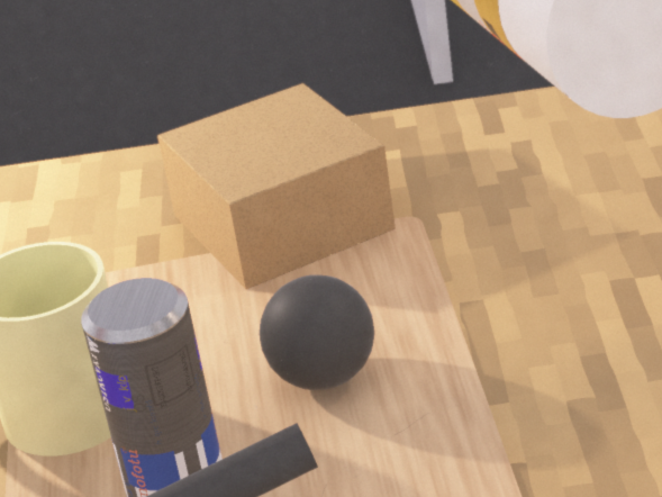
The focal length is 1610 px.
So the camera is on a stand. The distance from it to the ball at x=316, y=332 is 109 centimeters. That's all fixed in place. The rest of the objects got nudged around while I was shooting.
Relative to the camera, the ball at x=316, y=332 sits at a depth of 109 centimeters.
